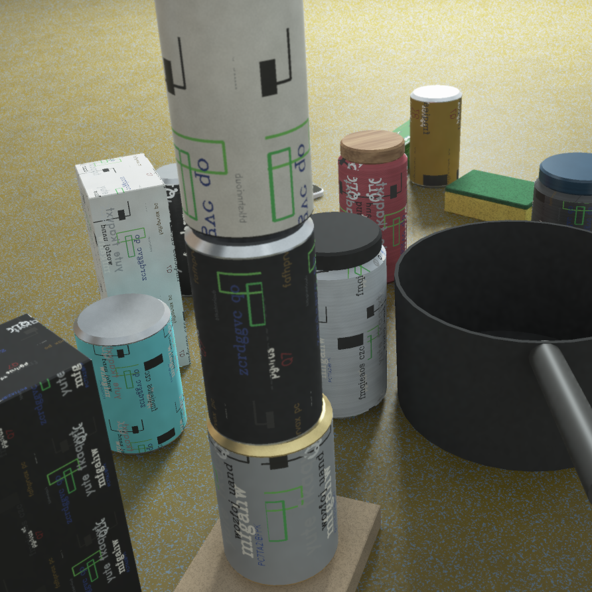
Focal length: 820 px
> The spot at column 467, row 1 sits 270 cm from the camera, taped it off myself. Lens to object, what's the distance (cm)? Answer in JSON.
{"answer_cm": 270}
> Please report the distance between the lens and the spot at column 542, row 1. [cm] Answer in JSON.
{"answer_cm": 262.8}
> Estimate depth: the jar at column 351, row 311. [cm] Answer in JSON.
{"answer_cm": 75.7}
